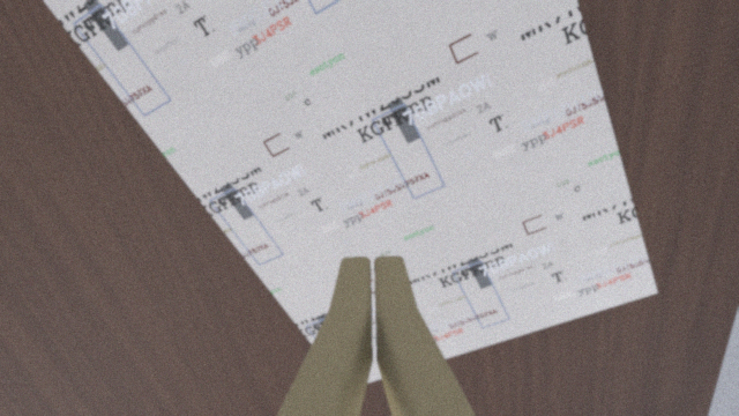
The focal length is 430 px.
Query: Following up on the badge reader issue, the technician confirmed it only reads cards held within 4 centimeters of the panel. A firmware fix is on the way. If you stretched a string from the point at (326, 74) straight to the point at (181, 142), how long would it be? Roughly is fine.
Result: 9 centimeters
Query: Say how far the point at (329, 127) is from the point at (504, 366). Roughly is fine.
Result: 20 centimeters
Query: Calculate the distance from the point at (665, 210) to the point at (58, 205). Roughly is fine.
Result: 34 centimeters
